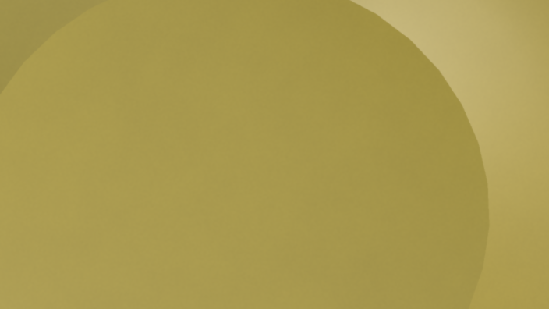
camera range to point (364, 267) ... 38.4 centimeters
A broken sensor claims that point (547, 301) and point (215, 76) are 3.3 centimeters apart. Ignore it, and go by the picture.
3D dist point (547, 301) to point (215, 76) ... 9.6 centimeters
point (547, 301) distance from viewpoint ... 37.4 centimeters
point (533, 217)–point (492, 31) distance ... 4.8 centimeters
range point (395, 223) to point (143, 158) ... 6.1 centimeters
